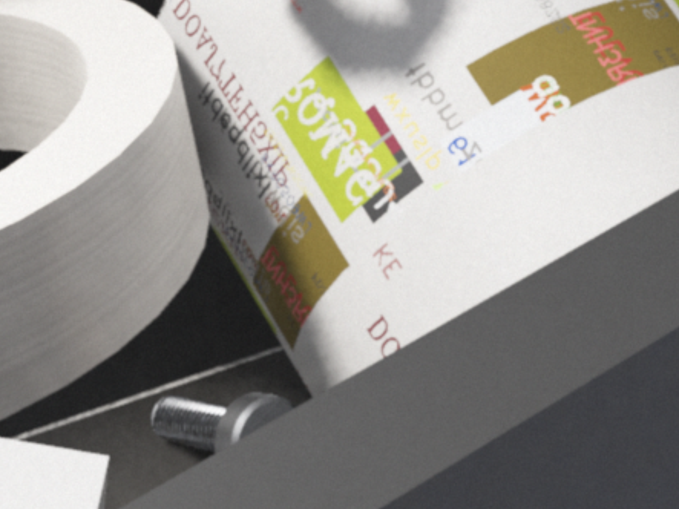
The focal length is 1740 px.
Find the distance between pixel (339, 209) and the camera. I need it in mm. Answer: I'd estimate 241 mm.
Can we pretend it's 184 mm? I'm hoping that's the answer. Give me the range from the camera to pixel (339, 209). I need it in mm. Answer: It's roughly 241 mm from the lens.
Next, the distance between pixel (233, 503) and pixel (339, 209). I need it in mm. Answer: Around 123 mm, point to point.
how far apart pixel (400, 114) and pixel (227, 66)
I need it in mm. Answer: approx 30 mm
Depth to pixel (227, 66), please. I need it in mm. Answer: 253 mm or so.
